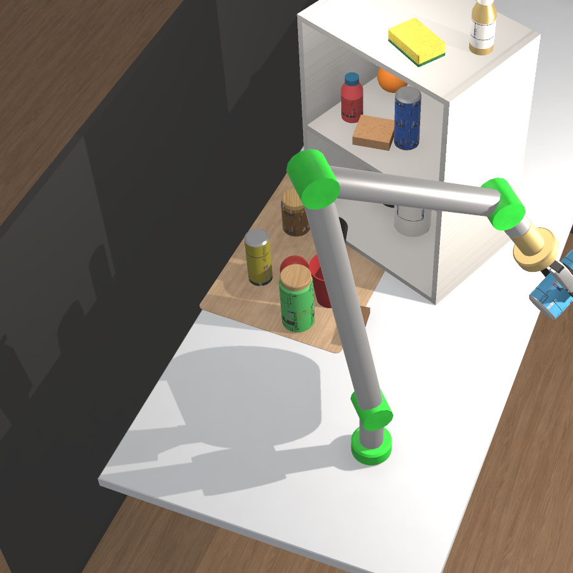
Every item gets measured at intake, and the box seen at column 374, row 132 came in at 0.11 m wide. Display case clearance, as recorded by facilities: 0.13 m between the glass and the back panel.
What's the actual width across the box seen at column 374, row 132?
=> 0.11 m.
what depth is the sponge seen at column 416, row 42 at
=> 3.04 m.
